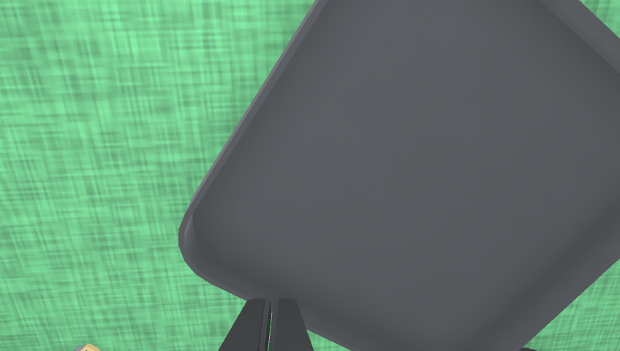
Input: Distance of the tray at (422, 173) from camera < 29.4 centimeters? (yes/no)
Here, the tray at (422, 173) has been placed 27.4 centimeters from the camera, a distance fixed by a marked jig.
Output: yes
